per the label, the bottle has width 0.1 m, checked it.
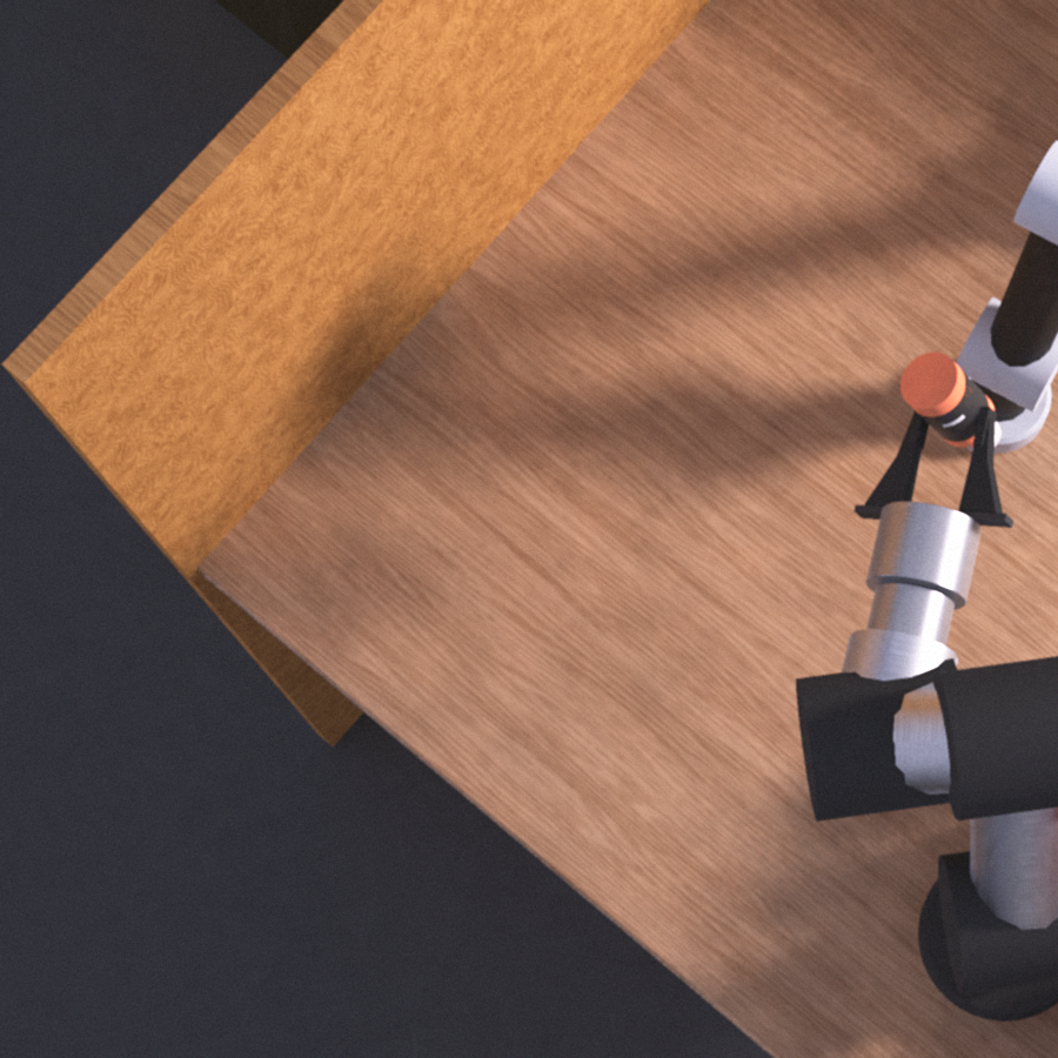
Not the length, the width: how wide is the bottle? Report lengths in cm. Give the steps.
Actual size = 10.0 cm (as stated)
No estimate is needed, so the answer is 10.0 cm.
